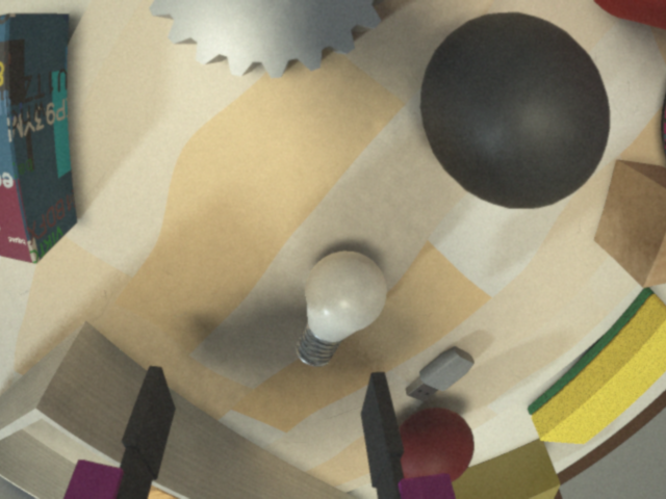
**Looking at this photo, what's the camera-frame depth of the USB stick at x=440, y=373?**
Roughly 0.147 m.

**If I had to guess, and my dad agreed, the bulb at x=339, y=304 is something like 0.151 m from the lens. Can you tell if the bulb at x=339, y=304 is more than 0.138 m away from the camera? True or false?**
false

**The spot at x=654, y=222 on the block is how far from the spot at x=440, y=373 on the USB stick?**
Around 0.106 m, point to point.

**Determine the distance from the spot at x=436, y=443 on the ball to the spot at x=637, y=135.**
0.156 m or so.

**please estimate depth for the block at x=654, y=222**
Close to 0.091 m.

